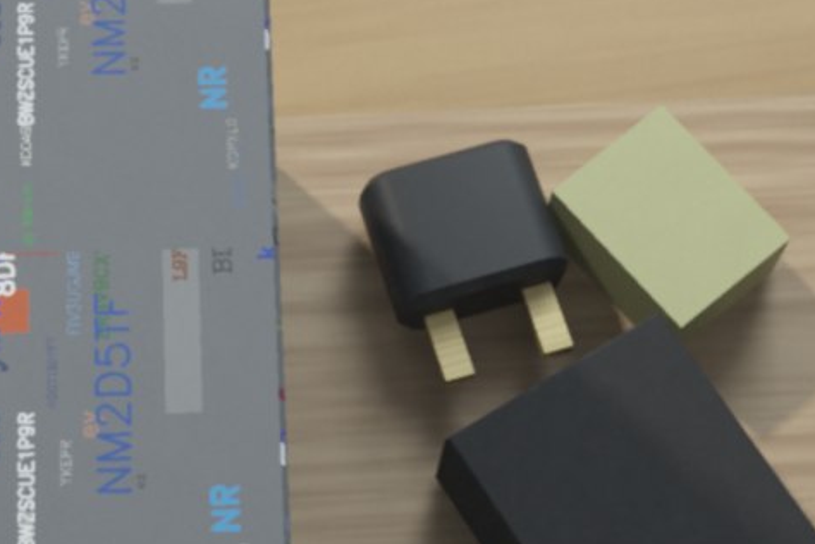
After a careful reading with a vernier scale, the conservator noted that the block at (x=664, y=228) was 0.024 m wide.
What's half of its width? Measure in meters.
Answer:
That comes to 0.012 m.
